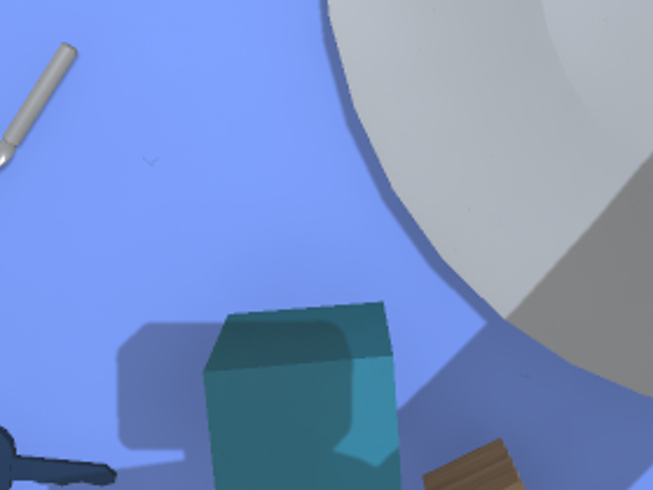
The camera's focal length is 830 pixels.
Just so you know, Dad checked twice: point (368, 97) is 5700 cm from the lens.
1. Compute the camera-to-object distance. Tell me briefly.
That 5700 cm doesn't fit this picture. I'd estimate 20.2 cm.
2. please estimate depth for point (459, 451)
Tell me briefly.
That's 24 cm.
